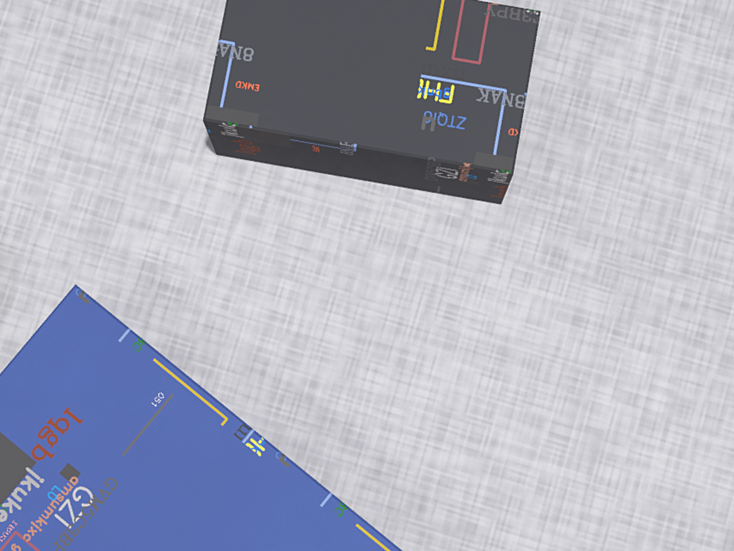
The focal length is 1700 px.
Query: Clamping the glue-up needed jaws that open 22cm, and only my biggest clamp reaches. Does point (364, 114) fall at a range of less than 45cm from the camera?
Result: no
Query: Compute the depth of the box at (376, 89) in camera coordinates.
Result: around 54.7cm
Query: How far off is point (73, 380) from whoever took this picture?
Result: around 54.7cm
